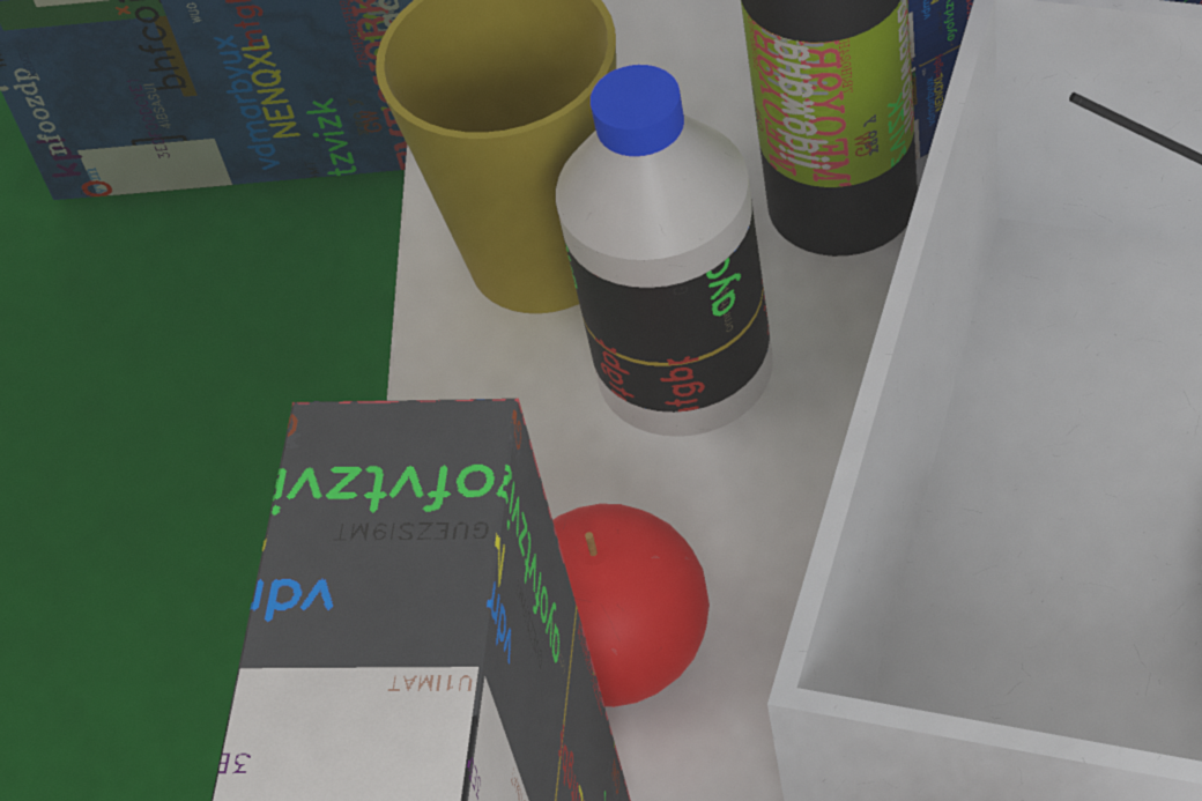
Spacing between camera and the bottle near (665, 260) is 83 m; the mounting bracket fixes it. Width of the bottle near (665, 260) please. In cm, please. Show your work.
83 m can't be right, so I'll go by the picture.
Distance: about 83.0 cm
Endpoints: (571, 270), (755, 229)
Size in the image = sqrt((755 - 571)^2 + (270 - 229)^2) = 189 px
Focal length: about 2390 px
Actual size = distance * size in the image / focal length = 83.0 * 189 / 2390 = 6.6 cm
